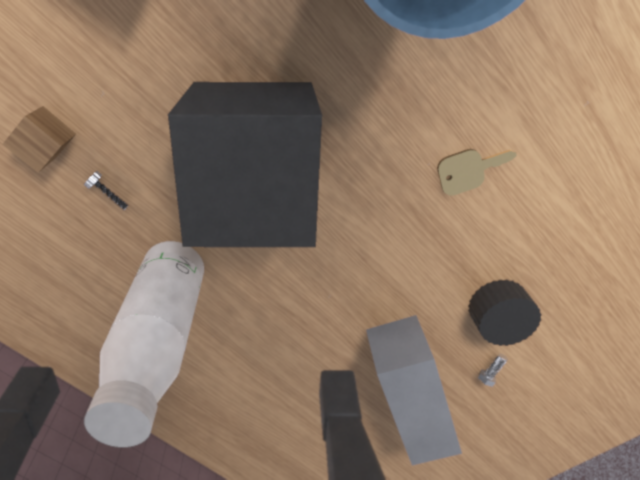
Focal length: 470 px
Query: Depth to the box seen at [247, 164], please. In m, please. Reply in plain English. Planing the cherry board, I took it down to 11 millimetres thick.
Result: The z-distance from the camera to the box seen at [247, 164] is 0.216 metres.
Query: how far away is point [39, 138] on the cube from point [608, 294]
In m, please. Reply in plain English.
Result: The 3D distance between point [39, 138] on the cube and point [608, 294] comes to 0.397 metres.
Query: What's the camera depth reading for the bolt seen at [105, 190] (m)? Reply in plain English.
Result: The depth of the bolt seen at [105, 190] is 0.285 metres.
